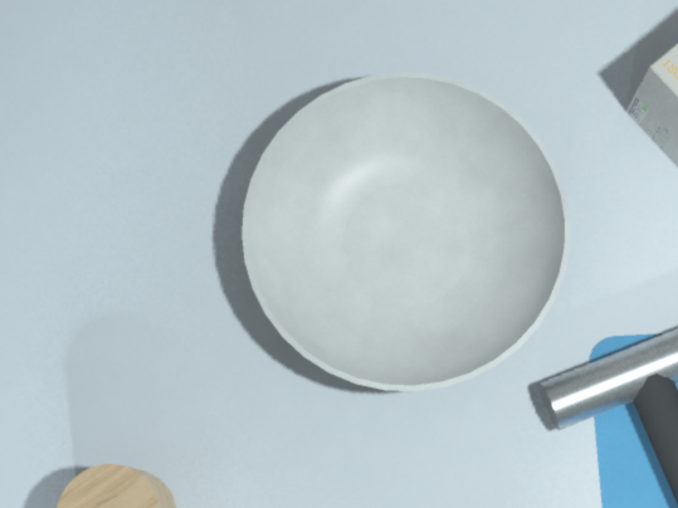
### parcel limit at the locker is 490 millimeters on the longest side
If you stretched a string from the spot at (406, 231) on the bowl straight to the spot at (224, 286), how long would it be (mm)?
Measured in 3D, the distance from the spot at (406, 231) on the bowl to the spot at (224, 286) is 106 millimeters.

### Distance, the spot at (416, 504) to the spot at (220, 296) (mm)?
Measured point to point, the spot at (416, 504) and the spot at (220, 296) are 157 millimeters apart.

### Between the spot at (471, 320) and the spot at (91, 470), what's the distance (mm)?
The 3D distance between the spot at (471, 320) and the spot at (91, 470) comes to 212 millimeters.

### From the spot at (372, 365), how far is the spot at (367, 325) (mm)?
Taking depth into account, the spot at (372, 365) and the spot at (367, 325) are 30 millimeters apart.

